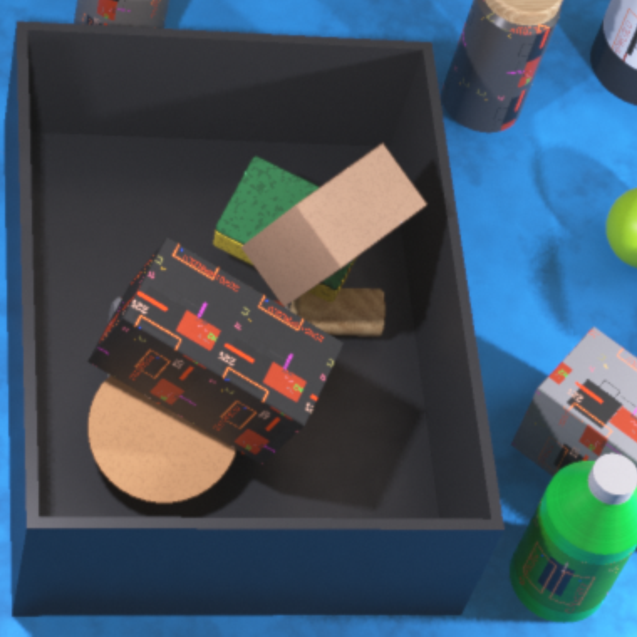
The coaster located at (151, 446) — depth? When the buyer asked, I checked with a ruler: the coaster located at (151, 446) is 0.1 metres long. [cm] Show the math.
Actual span ≈ 10.0 cm (from the question)
Endpoints: (88, 416), (208, 487)
Span in the image = √((208 − 88)² + (487 − 416)²) = 139 px
Focal length ≈ 2380 px
Depth = focal length × actual span ÷ span in the image = 2380 × 10.0 ÷ 139 = 171.2 cm
